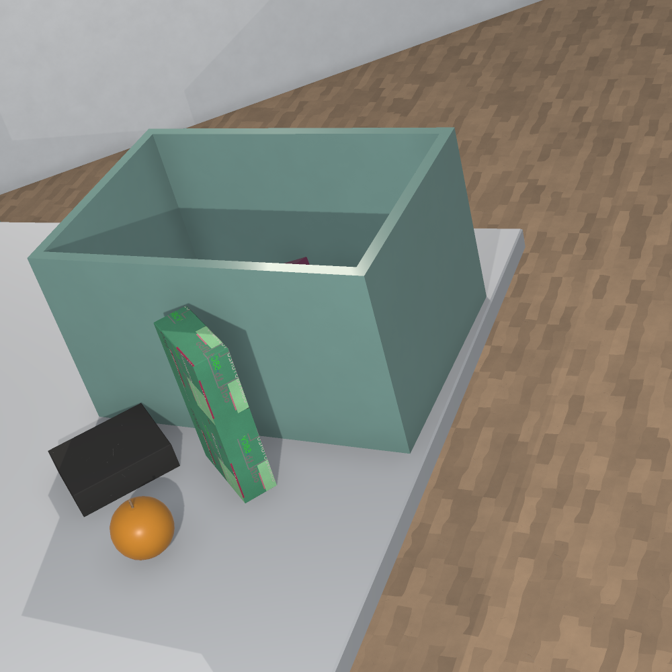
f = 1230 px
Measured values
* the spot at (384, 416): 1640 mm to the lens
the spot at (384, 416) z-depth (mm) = 1640
